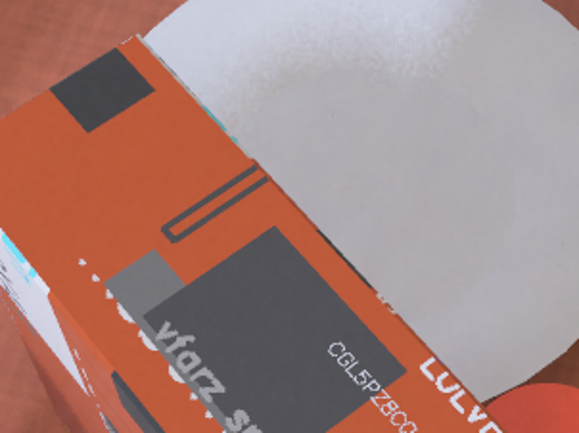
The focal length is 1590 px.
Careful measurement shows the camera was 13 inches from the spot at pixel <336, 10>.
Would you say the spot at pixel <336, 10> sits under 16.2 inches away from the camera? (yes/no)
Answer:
yes
